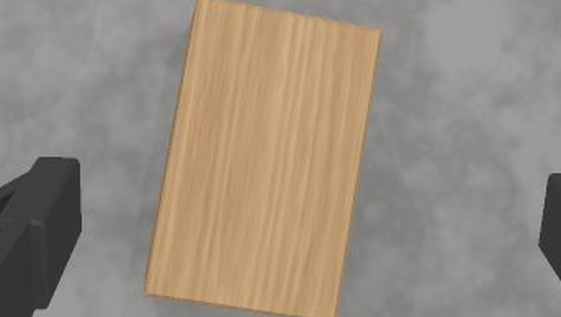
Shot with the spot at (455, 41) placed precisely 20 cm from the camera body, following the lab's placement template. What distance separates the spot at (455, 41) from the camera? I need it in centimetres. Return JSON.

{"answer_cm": 20}

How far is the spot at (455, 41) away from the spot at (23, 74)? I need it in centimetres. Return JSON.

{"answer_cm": 10}

